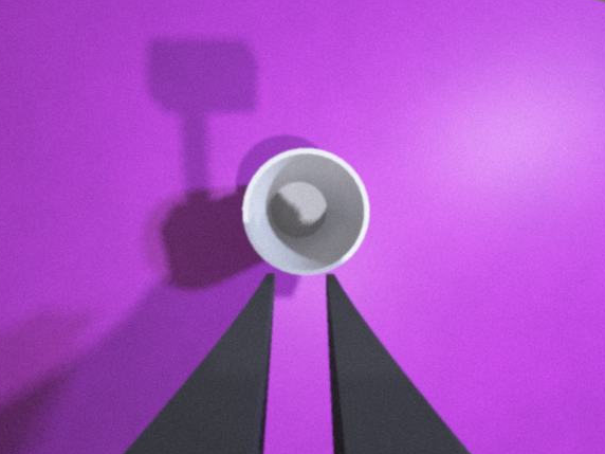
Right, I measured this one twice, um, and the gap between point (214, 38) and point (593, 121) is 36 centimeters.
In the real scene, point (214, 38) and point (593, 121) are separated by 36 centimeters, point to point.
